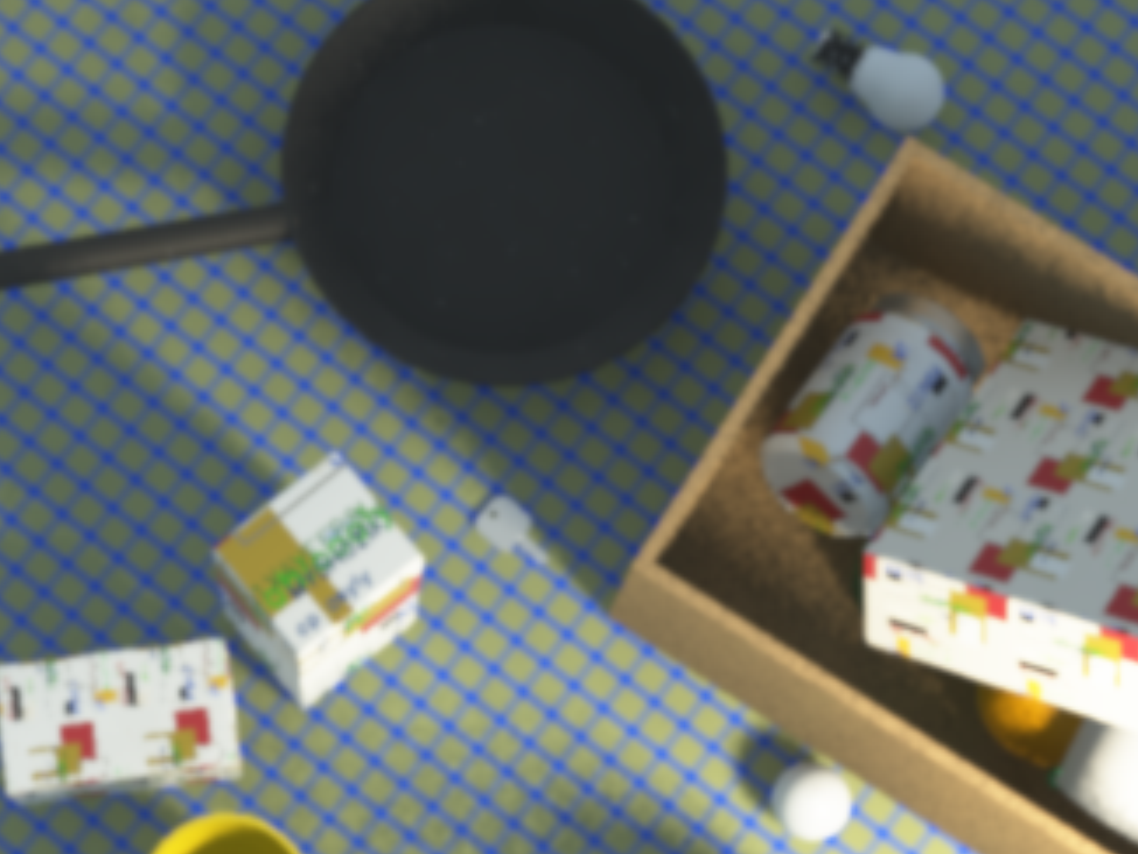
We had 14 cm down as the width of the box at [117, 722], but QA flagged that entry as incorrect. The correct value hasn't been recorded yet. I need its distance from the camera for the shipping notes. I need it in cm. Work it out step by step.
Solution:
Real size ≈ 6.9 cm
Edges: (108, 652), (124, 787)
Apparent size = √((124 - 108)² + (787 - 652)²) = 136 px
Focal length ≈ 3730 px
Distance = focal length × real size / apparent size = 3730 × 6.9 / 136 = 189.2 cm
